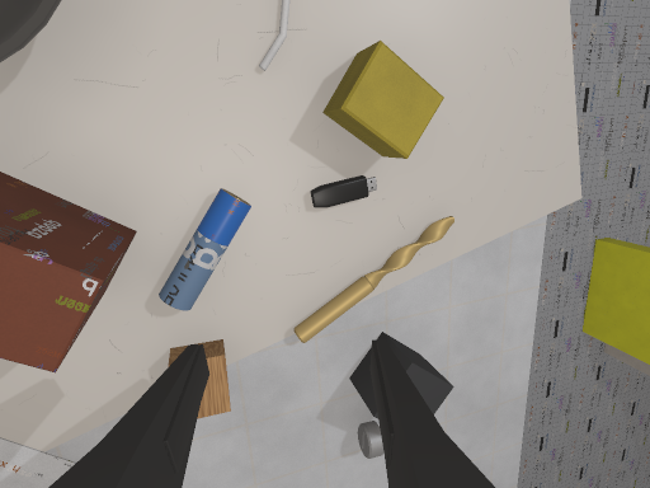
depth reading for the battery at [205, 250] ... 0.188 m
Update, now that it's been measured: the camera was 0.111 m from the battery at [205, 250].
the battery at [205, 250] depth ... 0.111 m
